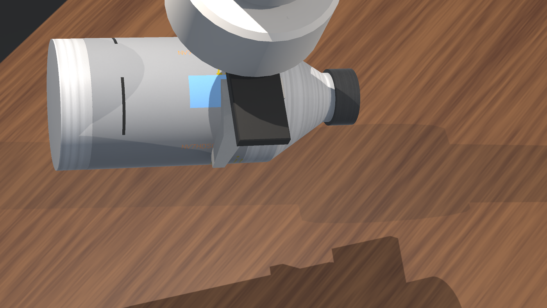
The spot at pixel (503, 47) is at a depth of 90.7 centimetres.
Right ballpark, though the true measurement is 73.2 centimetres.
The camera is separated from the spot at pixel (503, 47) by 73.2 centimetres.
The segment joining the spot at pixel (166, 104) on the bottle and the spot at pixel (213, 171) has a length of 21.6 centimetres.
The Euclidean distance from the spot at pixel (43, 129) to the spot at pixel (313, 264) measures 17.7 centimetres.
